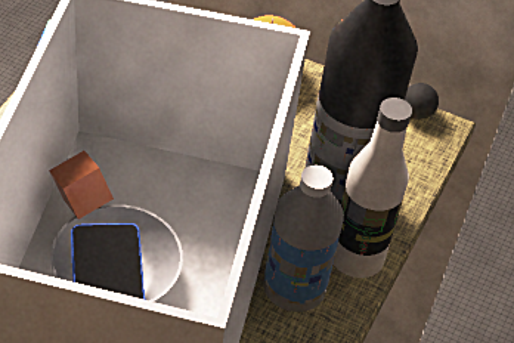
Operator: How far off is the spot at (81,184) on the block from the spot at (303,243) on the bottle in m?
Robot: 0.249
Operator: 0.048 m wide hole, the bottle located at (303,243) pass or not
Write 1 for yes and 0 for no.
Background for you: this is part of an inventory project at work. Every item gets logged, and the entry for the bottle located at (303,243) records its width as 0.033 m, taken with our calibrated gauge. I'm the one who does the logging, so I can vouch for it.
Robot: 1
